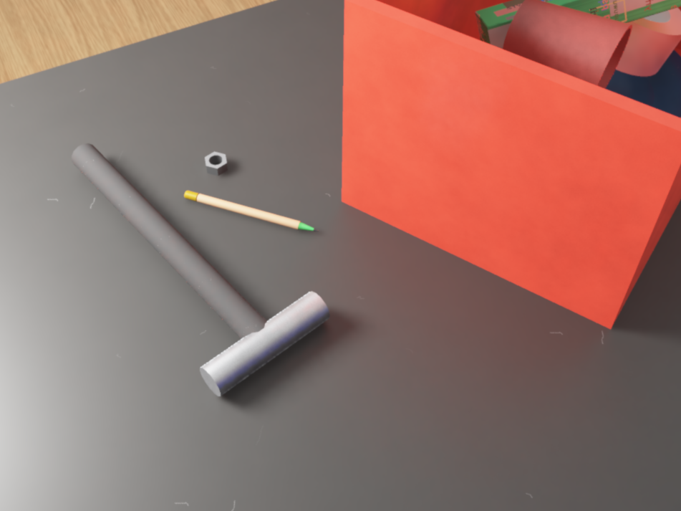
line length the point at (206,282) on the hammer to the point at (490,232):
0.236 m
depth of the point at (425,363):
0.745 m
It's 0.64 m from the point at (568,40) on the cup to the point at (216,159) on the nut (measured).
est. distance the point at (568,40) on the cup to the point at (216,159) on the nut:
0.64 m
